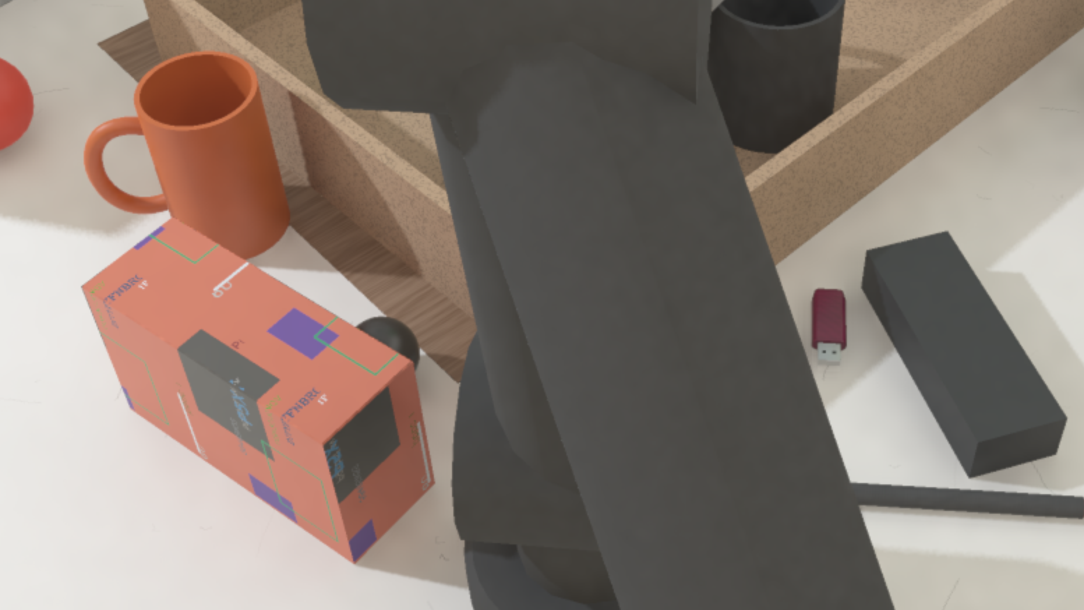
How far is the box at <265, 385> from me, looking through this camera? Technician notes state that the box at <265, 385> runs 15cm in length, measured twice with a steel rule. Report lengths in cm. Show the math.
True size = 15.0 cm (from the question)
Edges: (105, 269), (424, 492)
Size in the image = √((424 − 105)² + (492 − 269)²) = 389 px
Focal length ≈ 1540 px
Depth = focal length × true size ÷ size in the image = 1540 × 15.0 ÷ 389 = 59.4 cm
